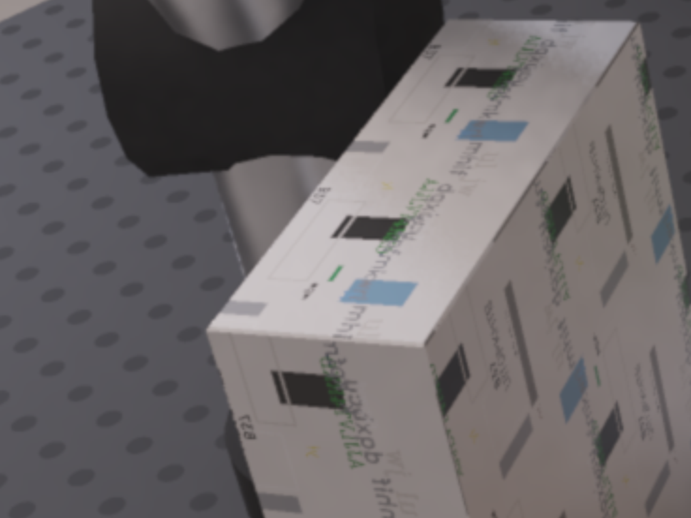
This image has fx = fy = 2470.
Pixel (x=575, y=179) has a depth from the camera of 67.4 centimeters.
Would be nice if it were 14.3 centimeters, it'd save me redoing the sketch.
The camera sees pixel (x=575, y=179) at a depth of 67.4 centimeters.
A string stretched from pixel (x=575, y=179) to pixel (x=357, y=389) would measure 10 centimeters.
